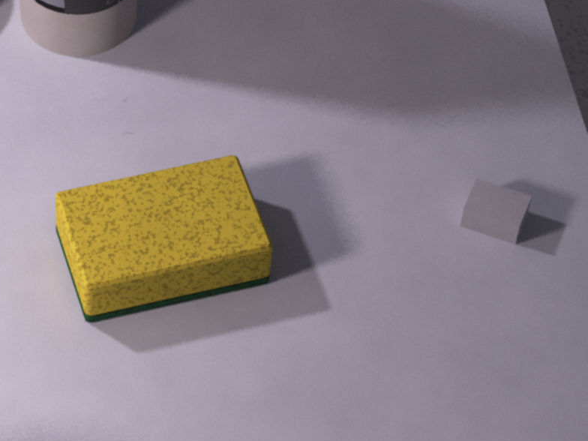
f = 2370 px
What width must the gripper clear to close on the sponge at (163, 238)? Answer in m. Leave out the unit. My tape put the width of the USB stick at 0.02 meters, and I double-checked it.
0.08
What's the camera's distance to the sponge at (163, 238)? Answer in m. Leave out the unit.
1.39
